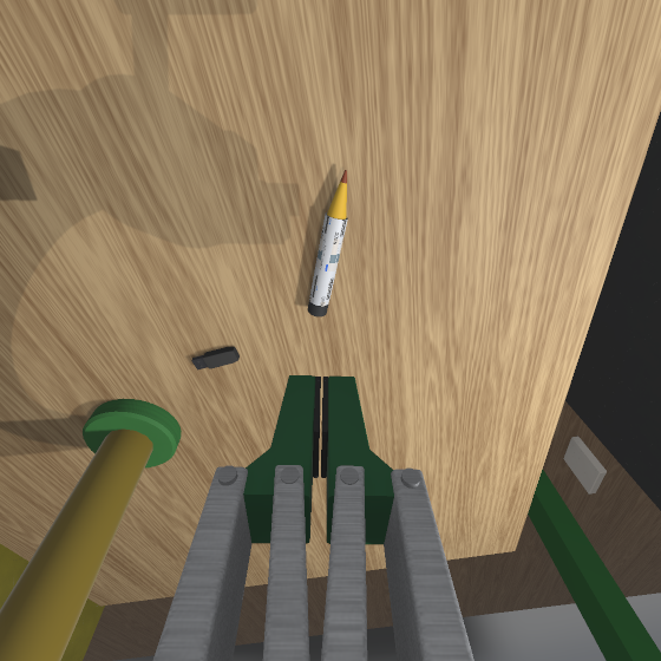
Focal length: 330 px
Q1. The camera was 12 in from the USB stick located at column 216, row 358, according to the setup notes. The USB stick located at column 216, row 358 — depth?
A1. 12 in

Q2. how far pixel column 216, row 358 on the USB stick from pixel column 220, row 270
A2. 3.3 in

